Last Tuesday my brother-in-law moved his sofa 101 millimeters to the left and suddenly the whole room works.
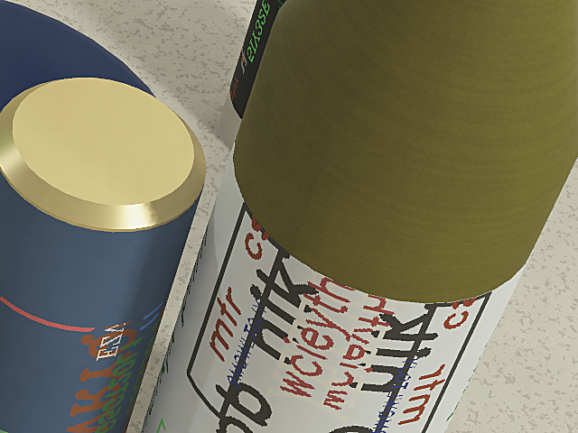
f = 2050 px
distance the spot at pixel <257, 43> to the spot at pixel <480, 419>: 145 millimeters
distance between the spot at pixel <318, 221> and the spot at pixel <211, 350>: 61 millimeters
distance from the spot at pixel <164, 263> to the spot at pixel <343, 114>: 86 millimeters
